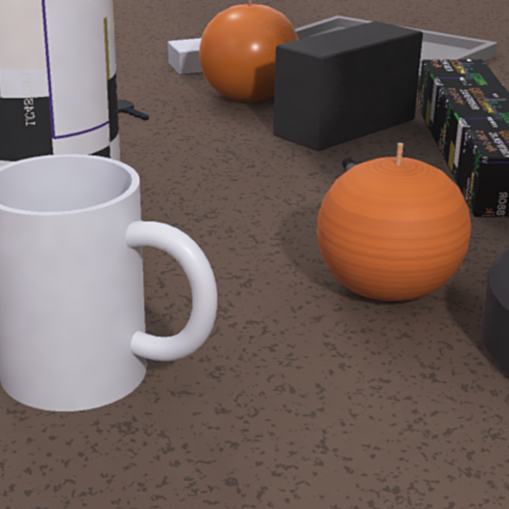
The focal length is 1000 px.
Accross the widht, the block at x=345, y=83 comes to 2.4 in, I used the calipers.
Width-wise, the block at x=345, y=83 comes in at 2.4 in.
